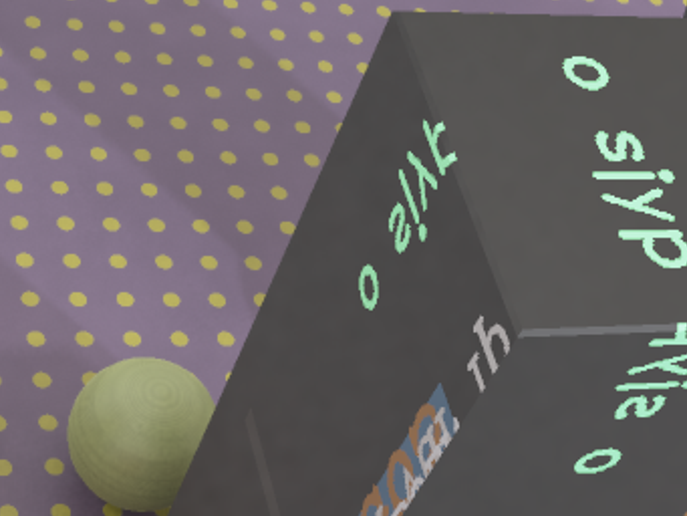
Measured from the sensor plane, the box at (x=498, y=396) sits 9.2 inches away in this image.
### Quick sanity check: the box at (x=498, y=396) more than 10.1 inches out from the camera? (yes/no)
No

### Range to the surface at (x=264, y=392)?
About 12 inches

